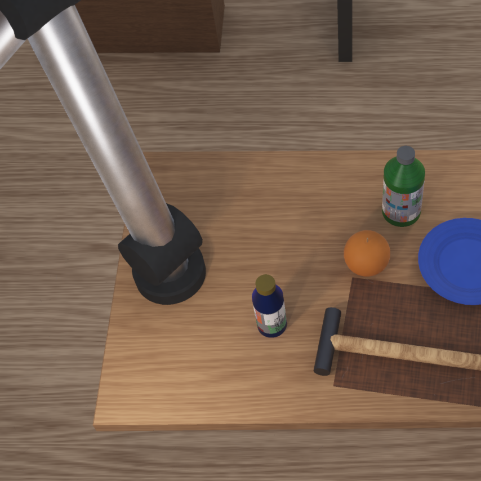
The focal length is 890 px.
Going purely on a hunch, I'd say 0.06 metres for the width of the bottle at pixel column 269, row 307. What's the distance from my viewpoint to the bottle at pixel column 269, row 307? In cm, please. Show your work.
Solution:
Physical span ≈ 4.7 cm
Edge pixels: (254, 308), (284, 303)
Apparent span = sqrt((284 - 254)^2 + (308 - 303)^2) = 30 px
Depth = focal length * physical span / apparent span = 890 * 4.7 / 30 = 139.4 cm
